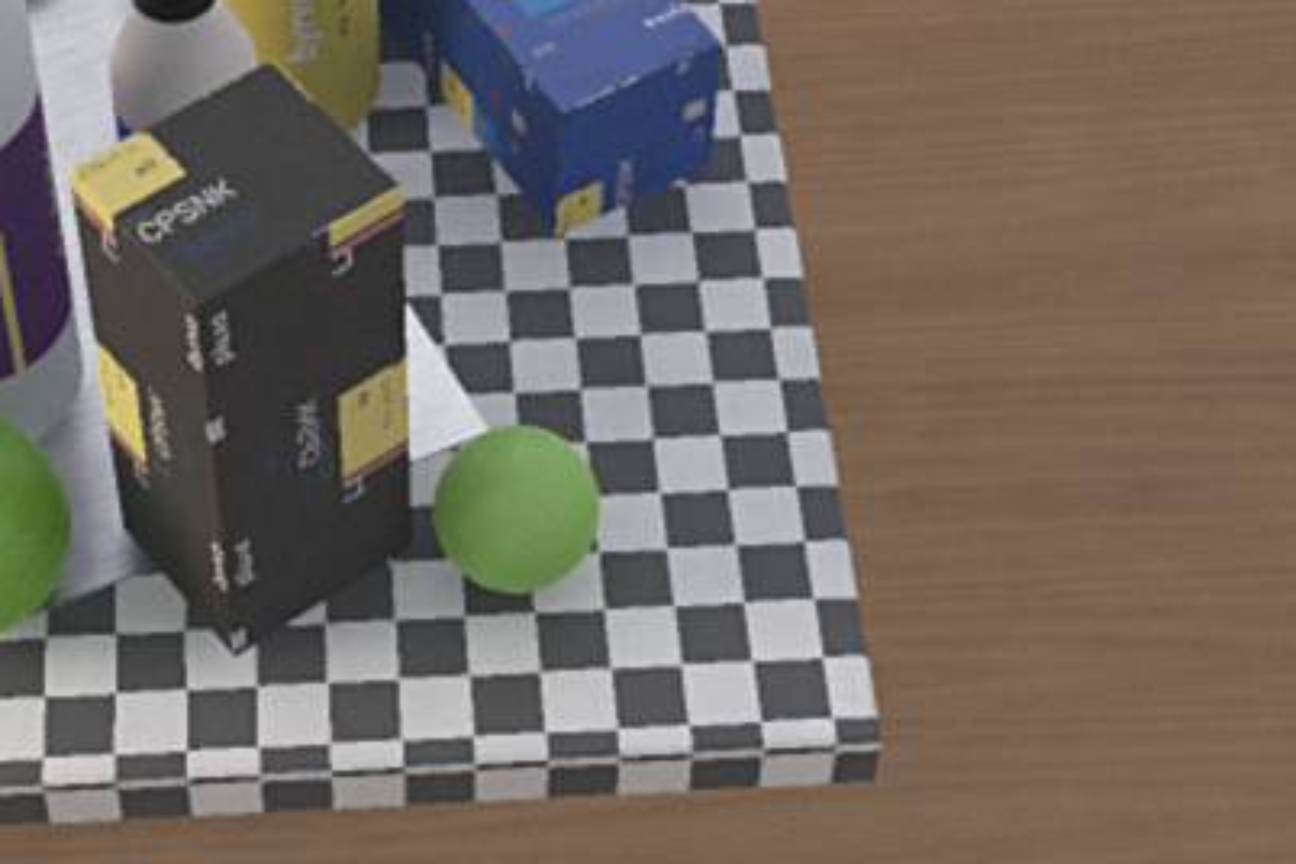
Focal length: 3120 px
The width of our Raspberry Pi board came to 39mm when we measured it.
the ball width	54mm.
